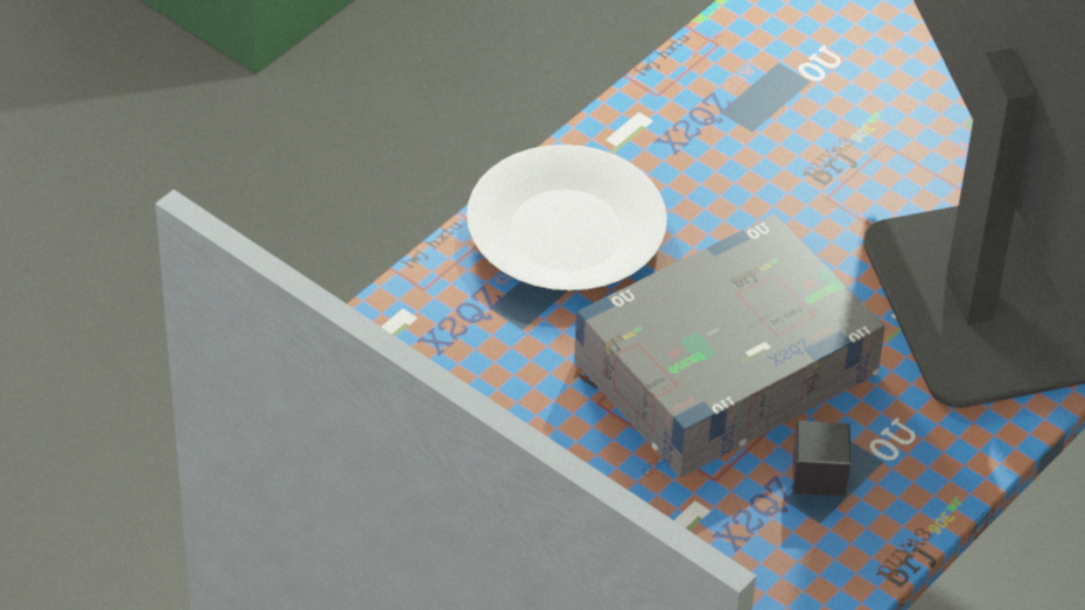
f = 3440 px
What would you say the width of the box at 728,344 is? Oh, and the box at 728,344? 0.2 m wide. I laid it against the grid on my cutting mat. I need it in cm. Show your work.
Physical size ~ 20.0 cm (from the question)
Answer: 20.0 cm
